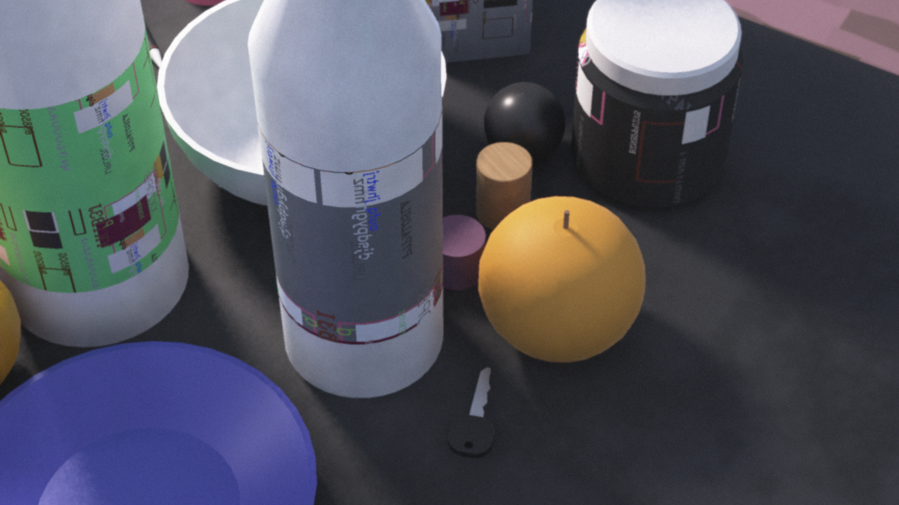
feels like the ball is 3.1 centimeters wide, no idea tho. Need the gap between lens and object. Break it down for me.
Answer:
Actual span: about 4.2 cm
Opposite edges: (488, 103), (563, 135)
Span in the image = sqrt((563 - 488)^2 + (135 - 103)^2) = 82 px
Focal length: about 1600 px
Depth = focal length * actual span / span in the image = 1600 * 4.2 / 82 = 82.0 cm
